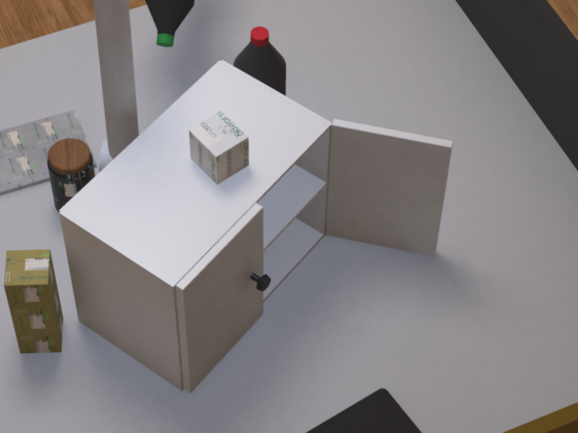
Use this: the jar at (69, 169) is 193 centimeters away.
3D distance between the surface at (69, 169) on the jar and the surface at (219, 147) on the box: 28 centimeters.
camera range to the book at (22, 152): 207 centimeters.
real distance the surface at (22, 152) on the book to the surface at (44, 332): 32 centimeters.
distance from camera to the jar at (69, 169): 193 centimeters.
